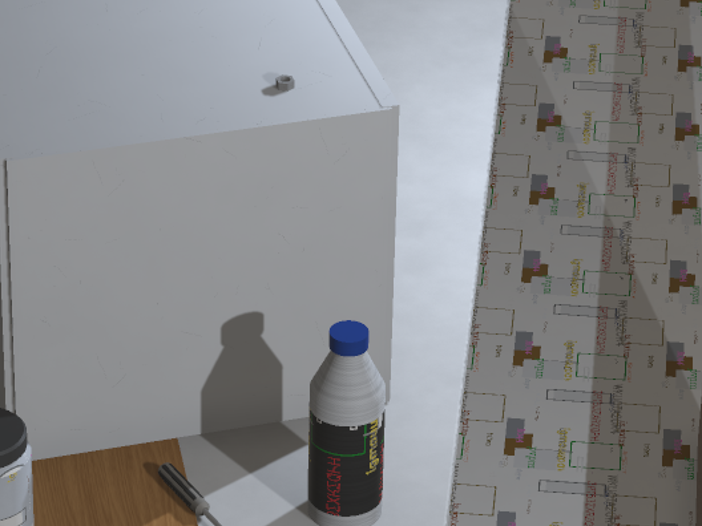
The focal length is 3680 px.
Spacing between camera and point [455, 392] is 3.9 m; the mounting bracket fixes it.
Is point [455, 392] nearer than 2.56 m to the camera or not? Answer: No.
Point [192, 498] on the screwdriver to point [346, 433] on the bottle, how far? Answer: About 0.19 m.
